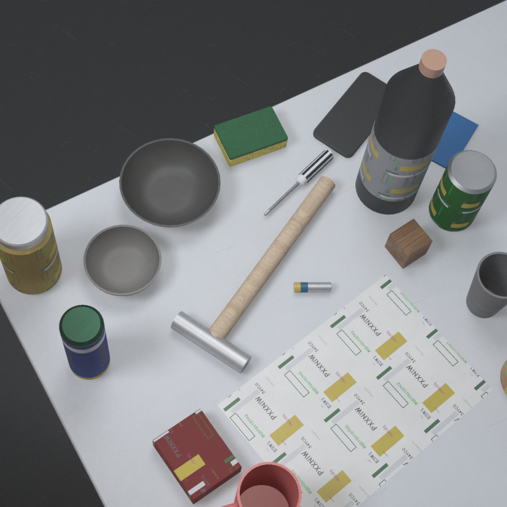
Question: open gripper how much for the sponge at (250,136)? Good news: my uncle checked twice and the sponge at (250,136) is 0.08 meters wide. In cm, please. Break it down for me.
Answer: Physical span = 8.0 cm (your figure)
Answer: 8.0 cm
